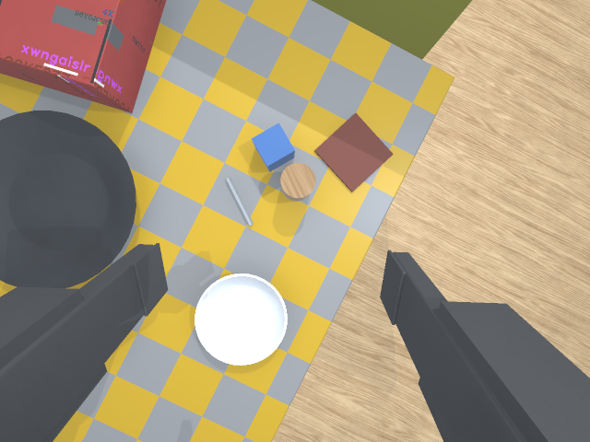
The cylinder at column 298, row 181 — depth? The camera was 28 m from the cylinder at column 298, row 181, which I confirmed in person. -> That 28 m doesn't fit this picture. I'd estimate 28 cm.
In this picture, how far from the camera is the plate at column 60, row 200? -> 31 cm, roughly.
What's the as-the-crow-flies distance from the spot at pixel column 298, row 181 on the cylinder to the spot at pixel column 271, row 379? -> Around 25 cm.
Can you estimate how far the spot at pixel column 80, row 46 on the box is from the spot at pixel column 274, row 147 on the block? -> I get 21 cm.
